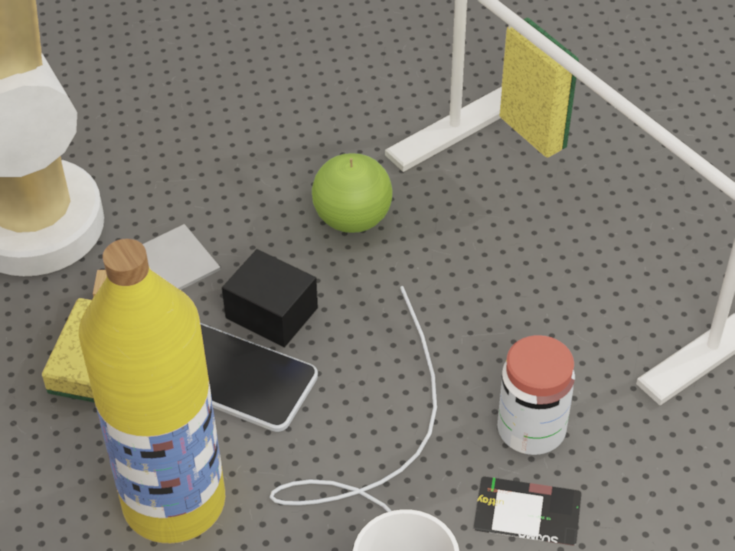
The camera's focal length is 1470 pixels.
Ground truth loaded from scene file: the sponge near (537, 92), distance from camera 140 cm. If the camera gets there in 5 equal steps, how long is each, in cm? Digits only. 28
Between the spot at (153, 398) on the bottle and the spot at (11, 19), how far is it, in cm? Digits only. 37.5
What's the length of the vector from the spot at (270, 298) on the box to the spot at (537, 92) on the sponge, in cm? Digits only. 31.9
